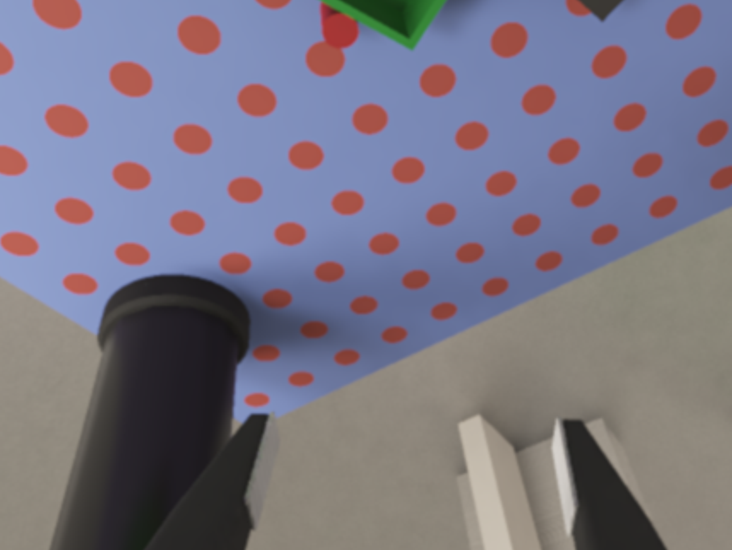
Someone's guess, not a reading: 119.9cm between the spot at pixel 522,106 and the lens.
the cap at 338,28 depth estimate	27.5cm
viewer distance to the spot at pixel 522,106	33.7cm
